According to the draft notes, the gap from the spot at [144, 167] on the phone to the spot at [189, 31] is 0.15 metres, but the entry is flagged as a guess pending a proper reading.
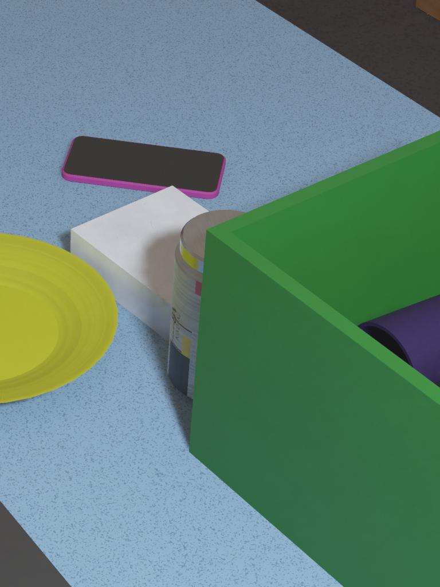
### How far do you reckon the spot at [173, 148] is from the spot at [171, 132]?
around 0.04 metres

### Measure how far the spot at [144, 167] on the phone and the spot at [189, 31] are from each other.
around 0.3 metres

